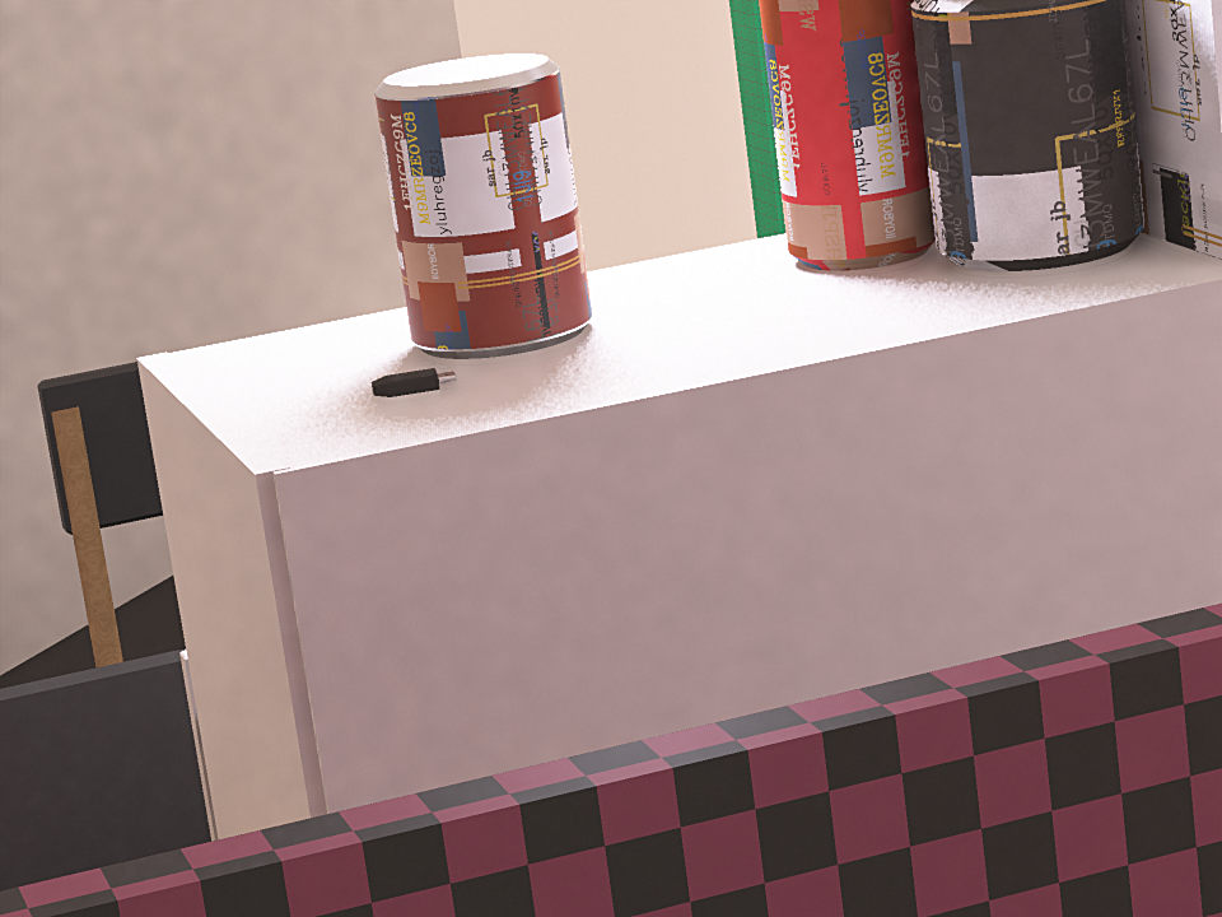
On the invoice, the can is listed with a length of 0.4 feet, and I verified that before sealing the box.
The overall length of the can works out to 0.4 feet.
